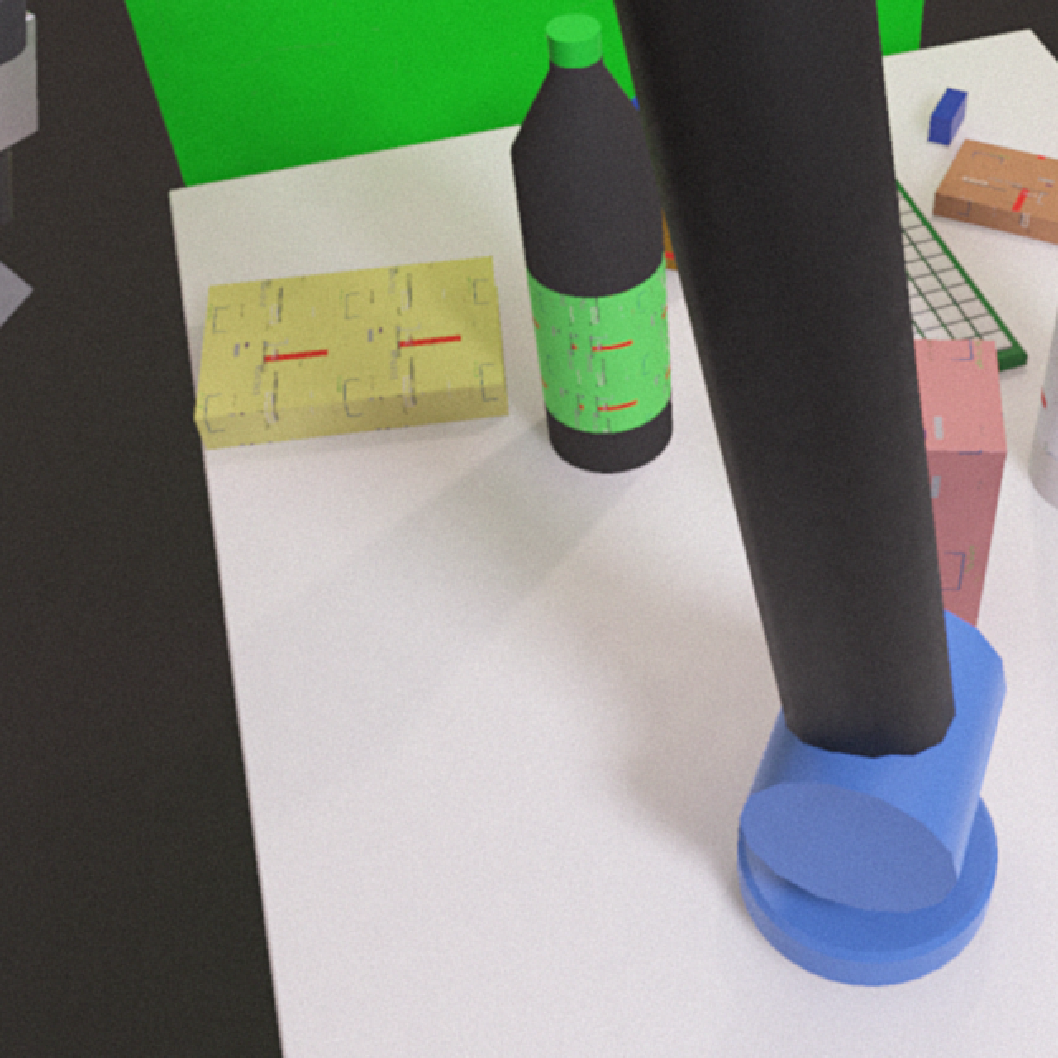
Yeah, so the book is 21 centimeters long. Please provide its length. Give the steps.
Actual size = 21.0 cm (your figure)
So the length is 21.0 cm.
